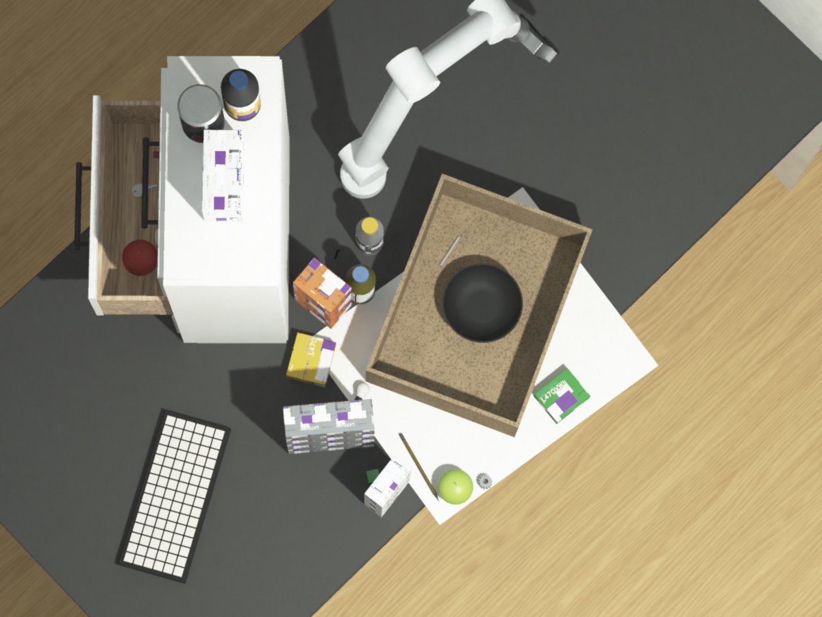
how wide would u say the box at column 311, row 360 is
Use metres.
roughly 0.07 m
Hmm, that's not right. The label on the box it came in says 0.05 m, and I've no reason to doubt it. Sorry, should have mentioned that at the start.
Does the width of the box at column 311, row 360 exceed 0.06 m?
no
